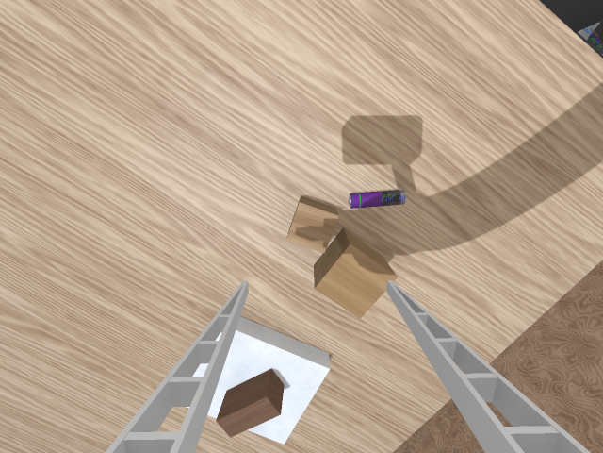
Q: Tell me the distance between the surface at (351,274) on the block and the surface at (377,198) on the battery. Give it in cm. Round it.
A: 7 centimeters
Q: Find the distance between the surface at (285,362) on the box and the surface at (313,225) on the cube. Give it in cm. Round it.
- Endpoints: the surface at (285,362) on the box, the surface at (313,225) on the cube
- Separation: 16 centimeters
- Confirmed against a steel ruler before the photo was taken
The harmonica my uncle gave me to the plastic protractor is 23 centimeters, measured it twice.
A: 16 centimeters
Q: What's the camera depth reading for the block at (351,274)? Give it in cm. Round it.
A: 22 centimeters
